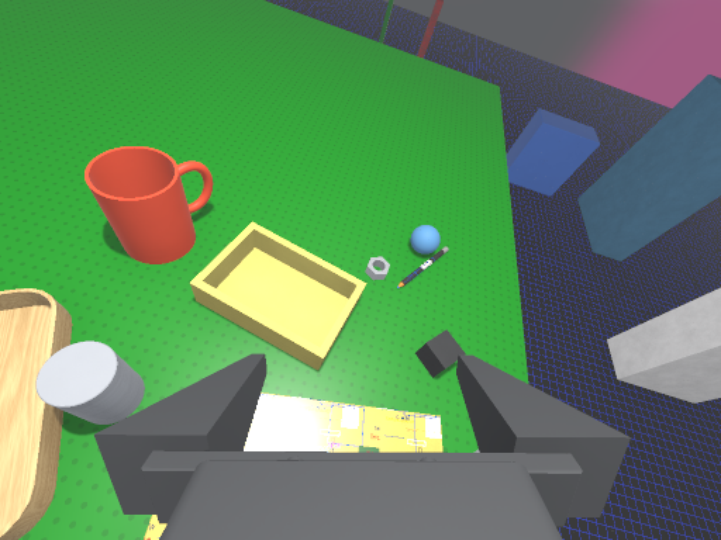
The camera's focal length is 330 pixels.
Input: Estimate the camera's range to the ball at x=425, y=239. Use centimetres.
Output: 42.3
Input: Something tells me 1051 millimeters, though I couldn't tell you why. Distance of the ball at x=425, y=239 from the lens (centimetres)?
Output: 42.3
